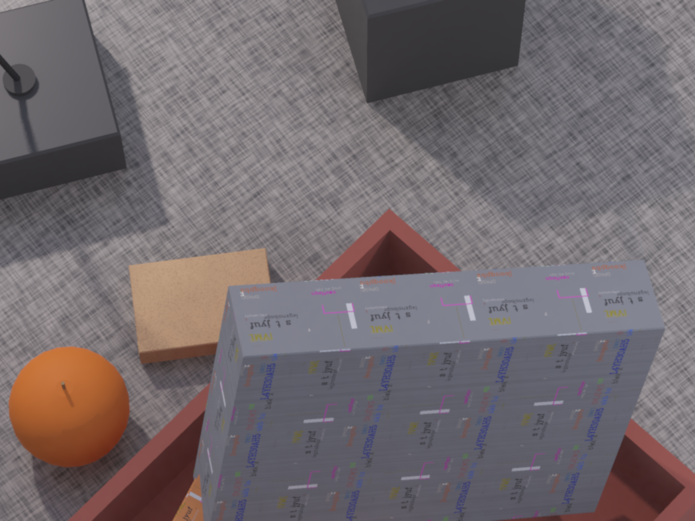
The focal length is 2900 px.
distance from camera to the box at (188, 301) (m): 2.08
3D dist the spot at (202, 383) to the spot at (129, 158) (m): 0.19
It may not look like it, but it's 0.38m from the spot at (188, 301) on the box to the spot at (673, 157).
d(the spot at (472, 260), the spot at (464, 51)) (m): 0.16
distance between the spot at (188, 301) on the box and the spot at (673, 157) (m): 0.38
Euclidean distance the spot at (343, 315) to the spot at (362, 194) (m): 0.36
